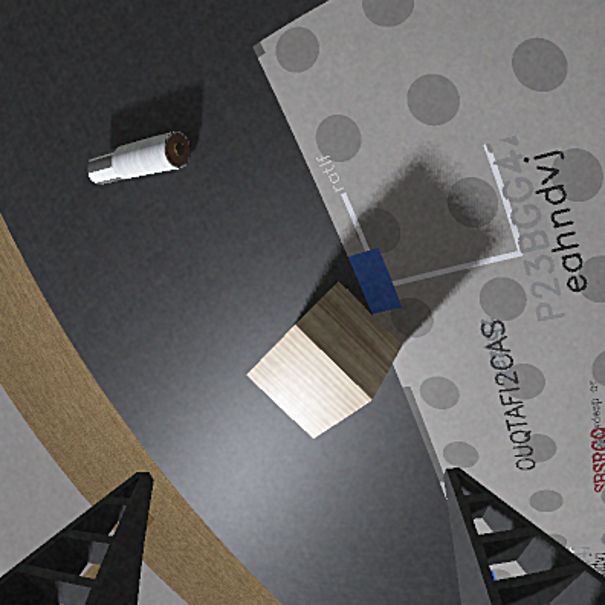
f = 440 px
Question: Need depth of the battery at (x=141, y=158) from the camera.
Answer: 20 cm

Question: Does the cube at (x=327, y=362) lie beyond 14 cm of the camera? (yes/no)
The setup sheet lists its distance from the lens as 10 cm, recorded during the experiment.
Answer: no

